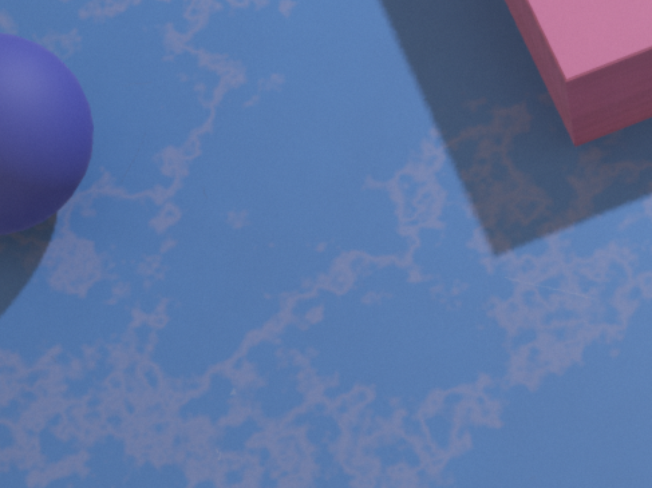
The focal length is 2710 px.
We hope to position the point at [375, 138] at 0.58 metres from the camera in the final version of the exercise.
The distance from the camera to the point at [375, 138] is 0.78 metres.
